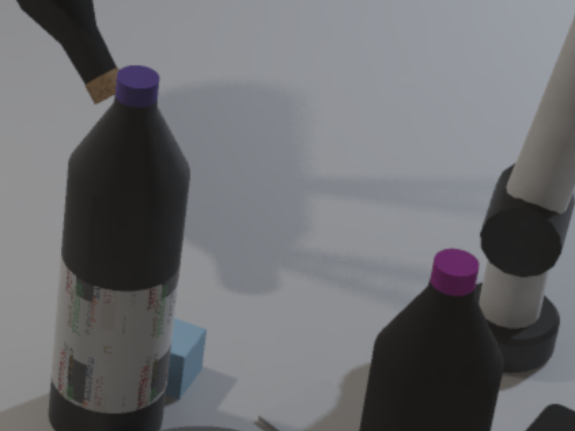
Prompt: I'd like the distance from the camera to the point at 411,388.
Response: 1.71 m

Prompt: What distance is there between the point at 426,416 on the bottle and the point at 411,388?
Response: 0.02 m

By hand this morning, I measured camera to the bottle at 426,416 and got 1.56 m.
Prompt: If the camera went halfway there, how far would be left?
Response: 0.78 m

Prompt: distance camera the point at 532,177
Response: 1.84 m

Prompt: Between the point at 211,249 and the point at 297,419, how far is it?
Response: 0.21 m

